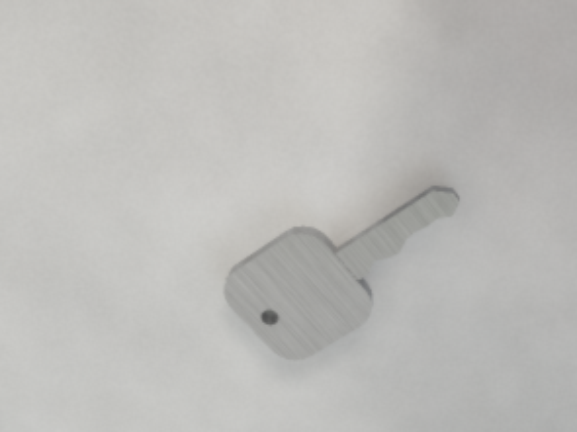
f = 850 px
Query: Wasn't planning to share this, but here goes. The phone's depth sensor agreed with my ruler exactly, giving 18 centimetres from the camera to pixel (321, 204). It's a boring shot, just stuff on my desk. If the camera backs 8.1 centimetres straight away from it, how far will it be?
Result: 26.1 centimetres.
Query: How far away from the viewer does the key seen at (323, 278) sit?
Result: Approximately 18.4 centimetres.
